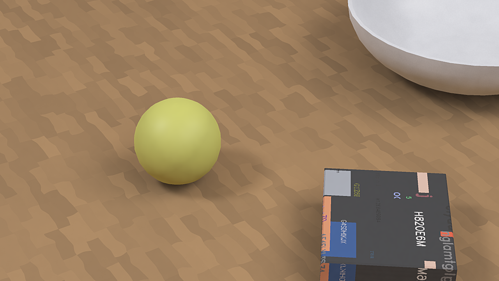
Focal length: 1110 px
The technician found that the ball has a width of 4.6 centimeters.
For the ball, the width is 4.6 centimeters.
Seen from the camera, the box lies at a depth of 54.1 centimeters.
